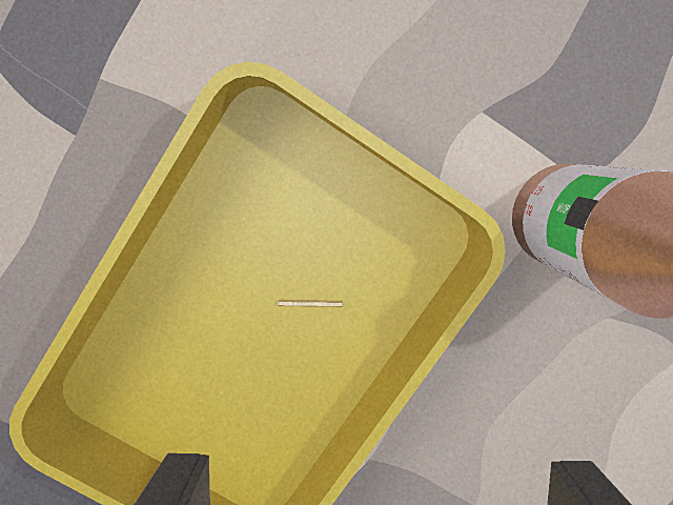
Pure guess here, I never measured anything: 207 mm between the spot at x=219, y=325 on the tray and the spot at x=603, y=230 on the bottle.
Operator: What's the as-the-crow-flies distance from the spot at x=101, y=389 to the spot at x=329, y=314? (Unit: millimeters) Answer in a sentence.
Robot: It's about 123 mm.
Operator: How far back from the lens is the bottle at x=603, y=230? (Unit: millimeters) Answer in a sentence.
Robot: The bottle at x=603, y=230 sits about 183 mm away.
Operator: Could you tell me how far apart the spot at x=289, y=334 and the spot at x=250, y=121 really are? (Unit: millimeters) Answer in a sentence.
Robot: They're about 105 mm apart.
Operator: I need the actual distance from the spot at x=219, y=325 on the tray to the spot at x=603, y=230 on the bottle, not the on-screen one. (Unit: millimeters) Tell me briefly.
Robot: Roughly 178 mm in a straight line.
